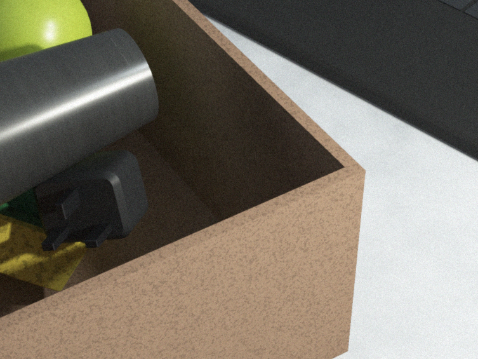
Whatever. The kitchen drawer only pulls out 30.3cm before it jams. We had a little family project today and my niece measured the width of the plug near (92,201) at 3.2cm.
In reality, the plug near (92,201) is 3.2cm wide.
